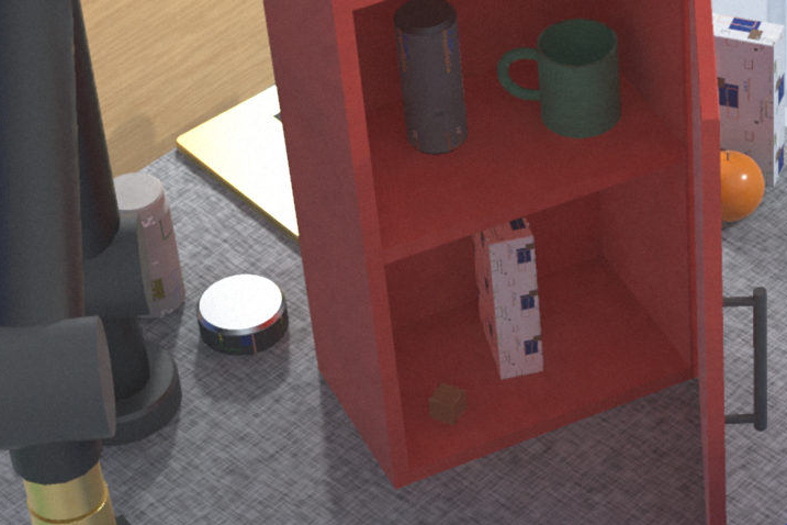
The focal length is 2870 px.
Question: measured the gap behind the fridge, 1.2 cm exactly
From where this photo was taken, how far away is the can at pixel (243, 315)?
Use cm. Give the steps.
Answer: Physical size: about 8.4 cm
Opposite edges: (197, 322), (286, 309)
Size in the image = sqrt((286 - 197)^2 + (322 - 309)^2) = 90 px
Depth = focal length * physical size / size in the image = 2870 * 8.4 / 90 = 267.9 cm
